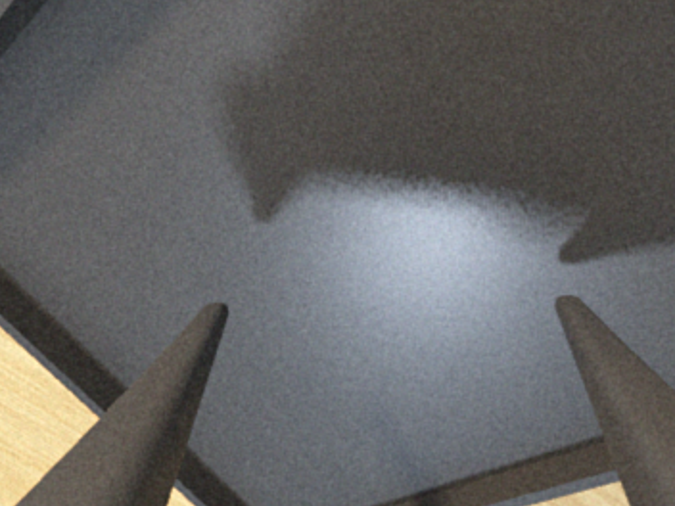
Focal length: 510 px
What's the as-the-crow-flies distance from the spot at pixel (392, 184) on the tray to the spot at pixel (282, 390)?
7.3 cm
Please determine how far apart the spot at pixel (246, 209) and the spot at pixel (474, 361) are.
6.9 cm
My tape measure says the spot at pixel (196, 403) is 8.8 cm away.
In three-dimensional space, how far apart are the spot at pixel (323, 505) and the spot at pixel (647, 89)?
14.9 cm
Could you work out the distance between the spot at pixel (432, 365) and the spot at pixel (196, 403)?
6.3 cm
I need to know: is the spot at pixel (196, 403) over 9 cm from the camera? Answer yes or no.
no
